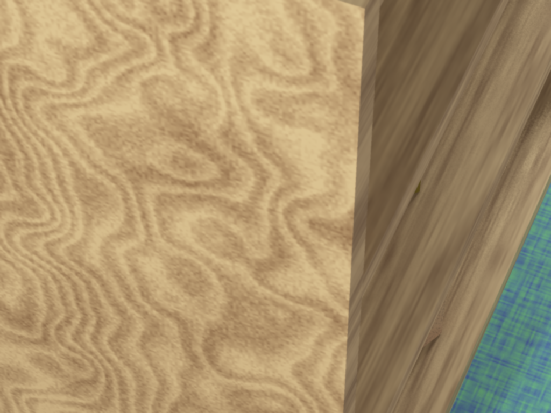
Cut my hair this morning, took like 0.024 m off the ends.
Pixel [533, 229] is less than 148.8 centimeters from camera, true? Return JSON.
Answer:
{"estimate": true}
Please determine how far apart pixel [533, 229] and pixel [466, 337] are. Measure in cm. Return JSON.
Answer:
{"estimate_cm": 10.8}
